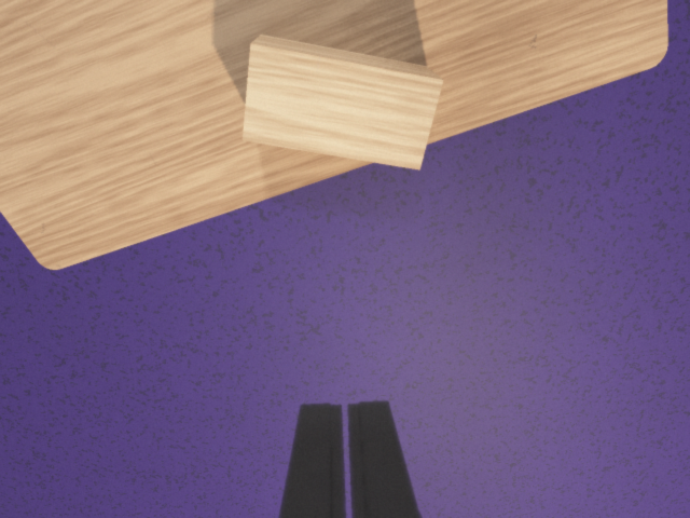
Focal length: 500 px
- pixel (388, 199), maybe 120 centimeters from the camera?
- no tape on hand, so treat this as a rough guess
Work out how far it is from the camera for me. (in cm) 24.9 centimeters
